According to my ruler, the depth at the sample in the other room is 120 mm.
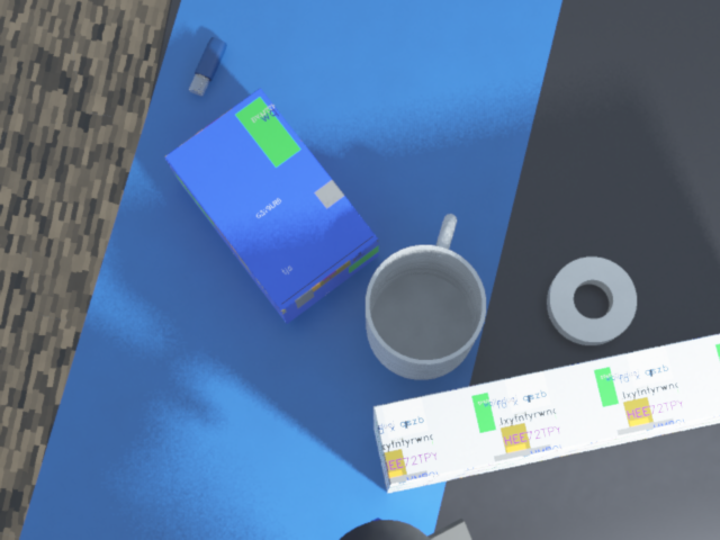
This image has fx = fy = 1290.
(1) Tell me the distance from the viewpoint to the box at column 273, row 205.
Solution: 1006 mm
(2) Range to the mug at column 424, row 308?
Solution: 1049 mm
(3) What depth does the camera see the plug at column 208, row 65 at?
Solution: 1081 mm
